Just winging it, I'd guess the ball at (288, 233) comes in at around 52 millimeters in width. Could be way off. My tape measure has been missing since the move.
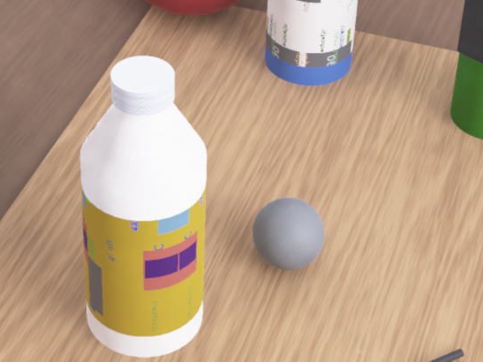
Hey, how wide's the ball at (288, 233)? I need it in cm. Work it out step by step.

Distance from the camera: about 73.5 cm
Opposite edges: (262, 207), (313, 259)
Span in the image = sqrt((313 - 262)^2 + (259 - 207)^2) = 73 px
Focal length: about 1350 px
Physical span = distance from the camera * span in the image / focal length = 73.5 * 73 / 1350 = 4.0 cm
